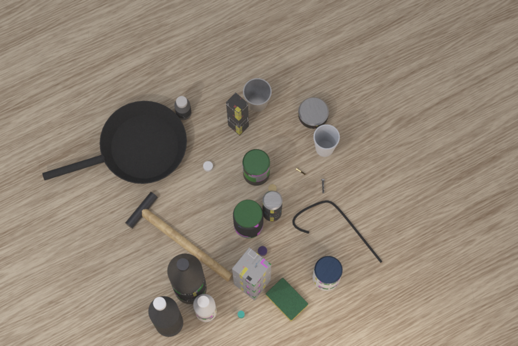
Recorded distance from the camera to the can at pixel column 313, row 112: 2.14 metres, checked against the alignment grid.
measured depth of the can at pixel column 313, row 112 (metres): 2.14
